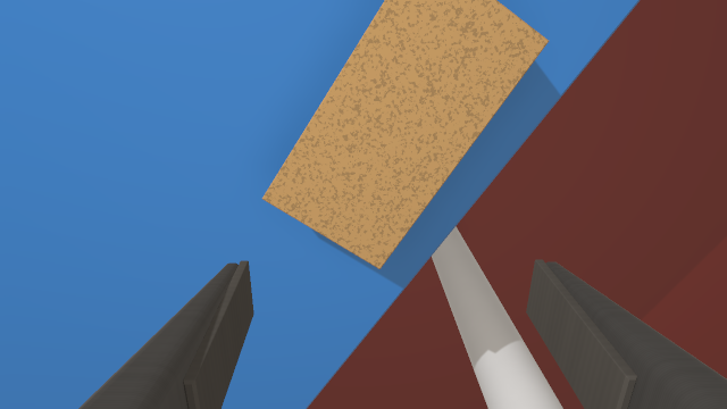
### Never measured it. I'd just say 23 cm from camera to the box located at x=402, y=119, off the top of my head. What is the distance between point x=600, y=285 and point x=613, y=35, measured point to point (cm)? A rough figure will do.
68 cm.

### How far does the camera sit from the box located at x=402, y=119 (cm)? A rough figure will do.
31 cm.

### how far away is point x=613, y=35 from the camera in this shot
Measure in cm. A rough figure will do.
107 cm.

